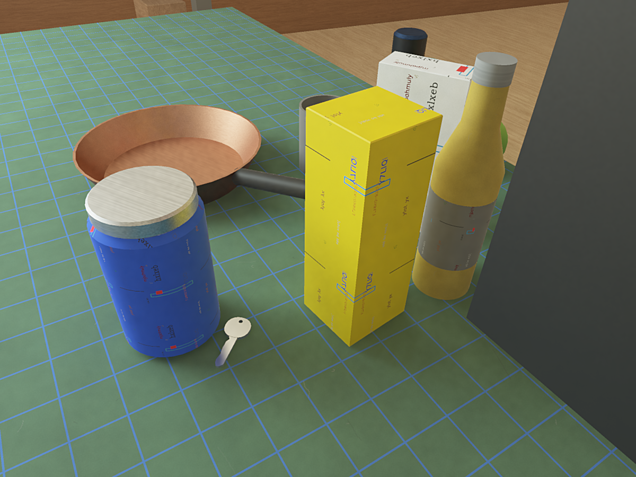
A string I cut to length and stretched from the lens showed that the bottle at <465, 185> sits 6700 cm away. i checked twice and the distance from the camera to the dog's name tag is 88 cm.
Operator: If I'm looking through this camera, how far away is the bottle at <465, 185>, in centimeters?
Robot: Roughly 40.1 cm. The 6700 cm figure must have the wrong number or unit.
